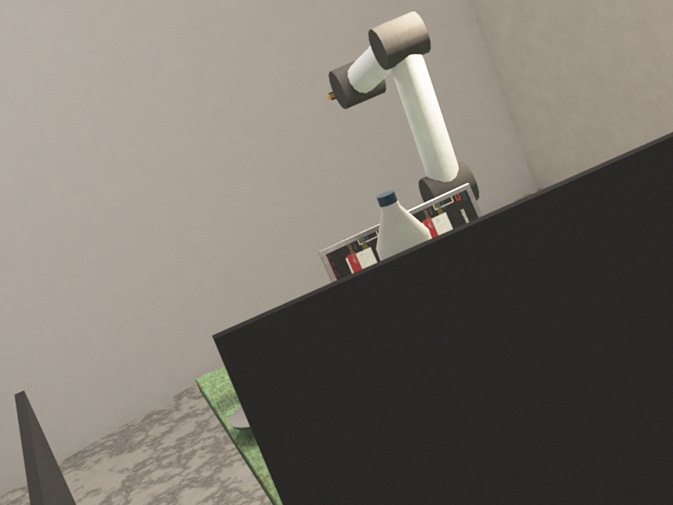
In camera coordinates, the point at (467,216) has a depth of 8.9 ft.
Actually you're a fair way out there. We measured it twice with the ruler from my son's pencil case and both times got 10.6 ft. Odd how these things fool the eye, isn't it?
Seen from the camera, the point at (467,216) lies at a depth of 10.6 ft.
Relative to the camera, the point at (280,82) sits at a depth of 22.3 ft.
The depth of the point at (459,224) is 10.6 ft.
